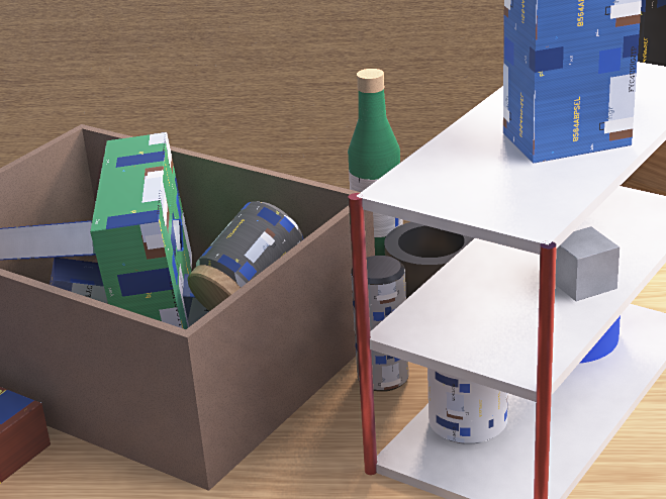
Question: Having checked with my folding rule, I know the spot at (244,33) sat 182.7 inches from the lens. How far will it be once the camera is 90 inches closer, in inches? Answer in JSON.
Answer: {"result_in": 92.7}

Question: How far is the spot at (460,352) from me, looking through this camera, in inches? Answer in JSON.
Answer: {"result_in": 44.1}

